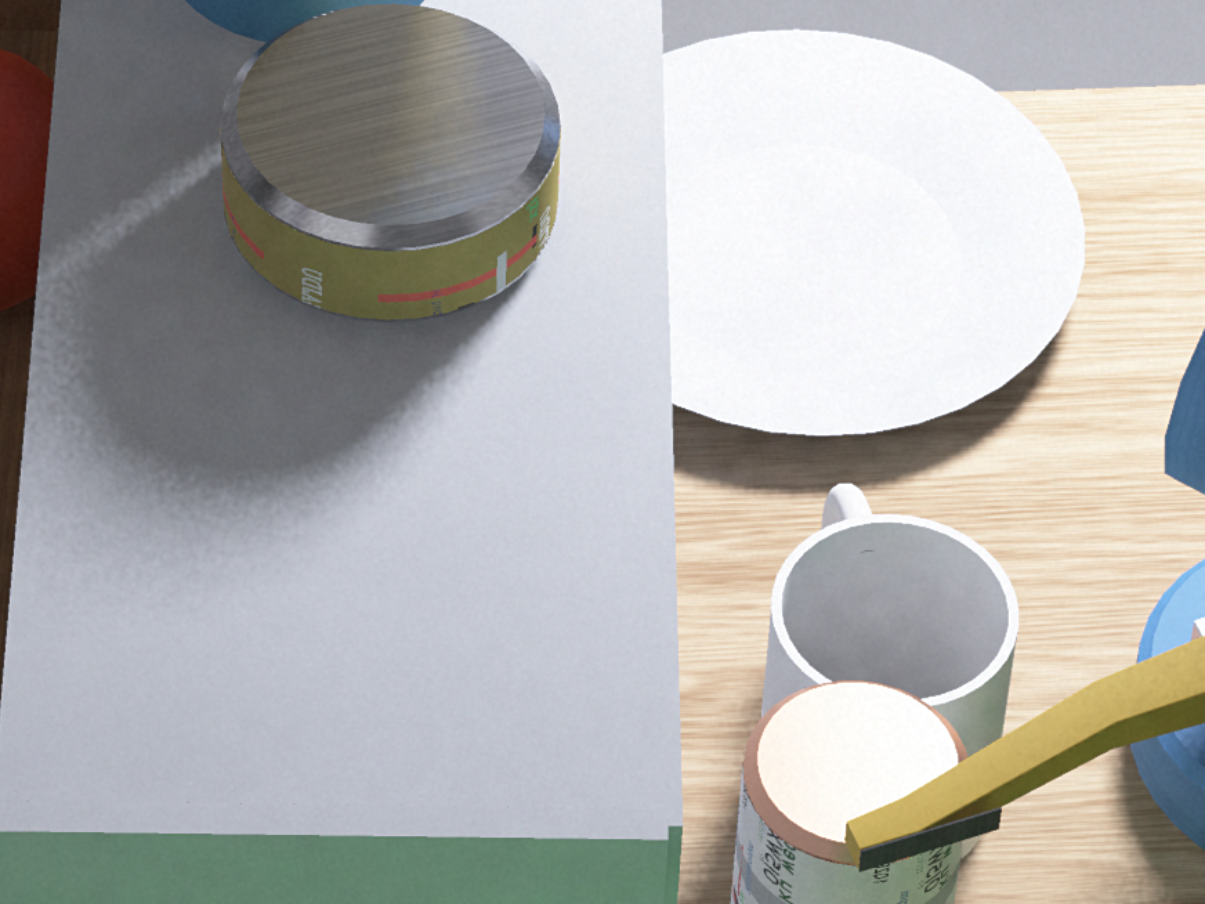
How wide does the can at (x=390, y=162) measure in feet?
around 0.3 ft
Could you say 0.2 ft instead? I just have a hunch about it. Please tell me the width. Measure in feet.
around 0.3 ft
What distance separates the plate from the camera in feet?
around 5.9 ft
